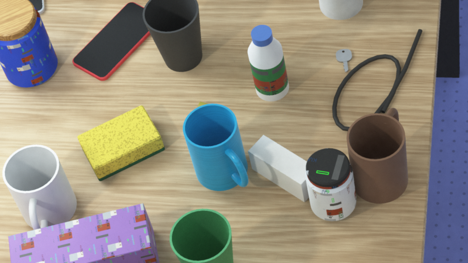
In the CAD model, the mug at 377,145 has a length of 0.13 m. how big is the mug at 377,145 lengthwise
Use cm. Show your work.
Physical size ≈ 13.0 cm, as given
No estimate is needed, so the answer is 13.0 cm.
